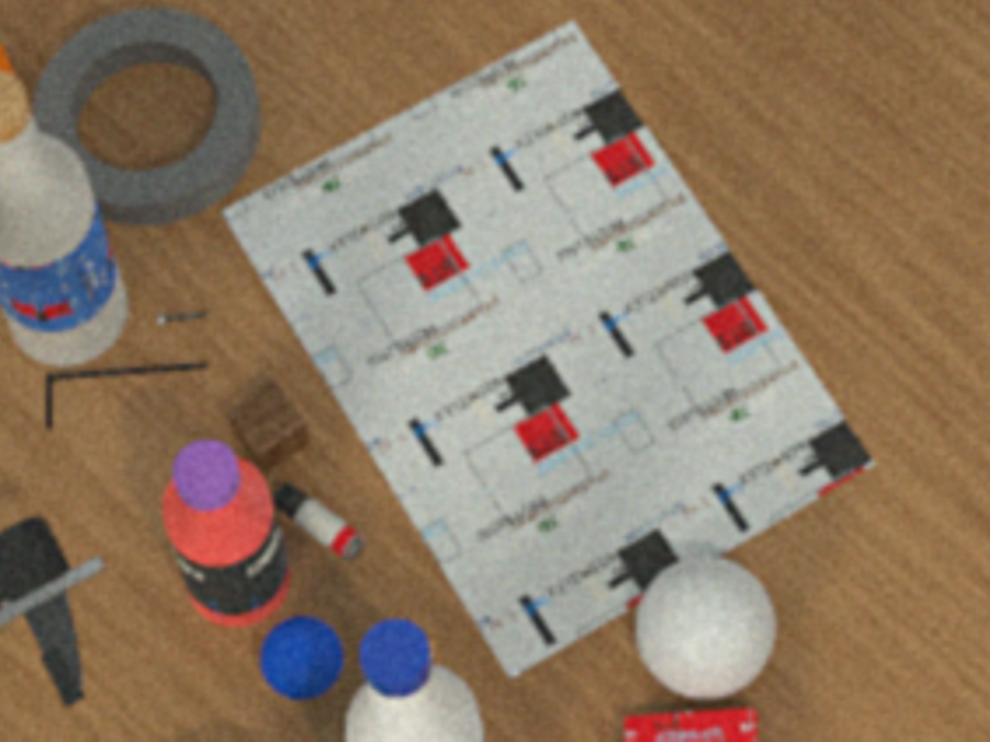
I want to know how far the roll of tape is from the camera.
2.23 meters.

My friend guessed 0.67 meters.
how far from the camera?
It's roughly 2.23 meters from the lens.

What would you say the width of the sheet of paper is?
I'd estimate 0.21 meters.

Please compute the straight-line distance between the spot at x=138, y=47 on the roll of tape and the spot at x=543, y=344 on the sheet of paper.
The distance is about 0.27 meters.

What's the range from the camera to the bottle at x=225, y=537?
I'd say 2 meters.

